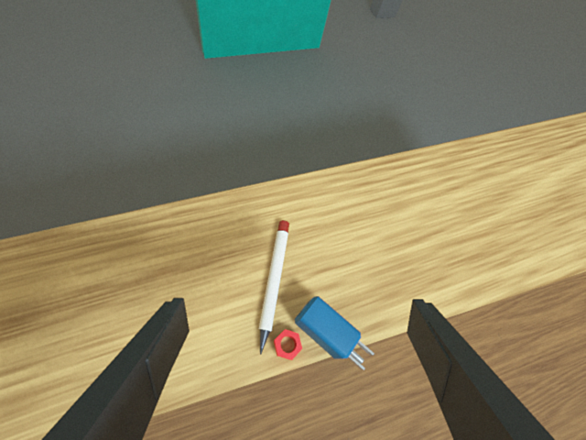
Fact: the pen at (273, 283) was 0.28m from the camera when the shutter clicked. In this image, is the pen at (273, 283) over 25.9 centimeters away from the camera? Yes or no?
yes
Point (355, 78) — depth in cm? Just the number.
186.1
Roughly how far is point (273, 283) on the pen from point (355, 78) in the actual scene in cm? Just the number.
189.2
